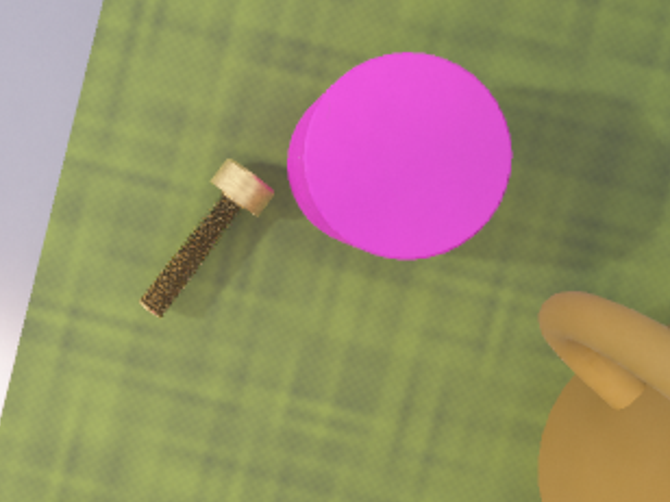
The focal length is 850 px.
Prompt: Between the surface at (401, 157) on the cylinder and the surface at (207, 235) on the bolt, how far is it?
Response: approx 5.7 cm

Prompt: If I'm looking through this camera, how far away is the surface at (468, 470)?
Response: I'd estimate 23.6 cm.

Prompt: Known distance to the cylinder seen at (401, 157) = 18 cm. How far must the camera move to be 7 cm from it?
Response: Going by the figure you gave, it's 11 cm.

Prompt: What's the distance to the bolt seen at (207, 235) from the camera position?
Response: The depth is 21.1 cm.

